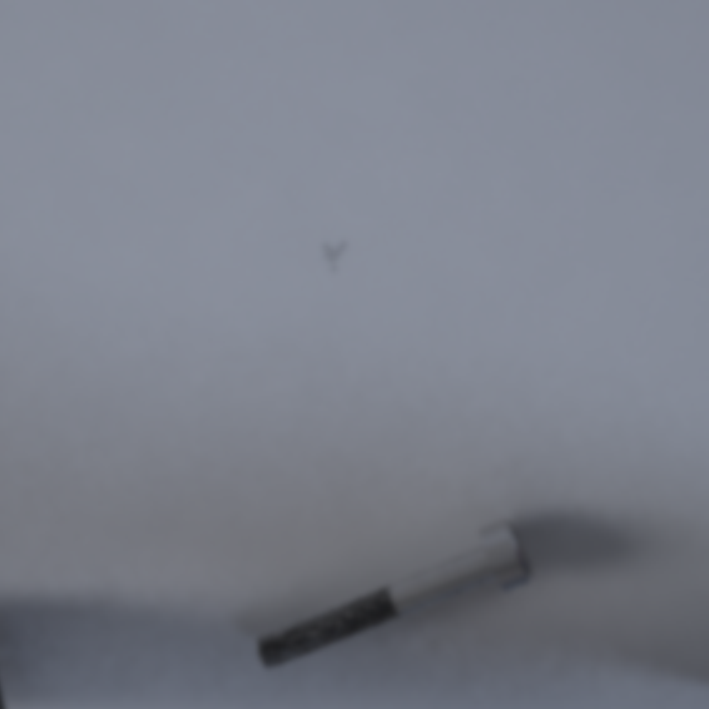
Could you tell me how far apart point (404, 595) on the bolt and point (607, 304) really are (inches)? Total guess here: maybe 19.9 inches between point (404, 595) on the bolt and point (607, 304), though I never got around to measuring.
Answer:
1.1 inches
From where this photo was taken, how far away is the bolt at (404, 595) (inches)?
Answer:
2.7 inches
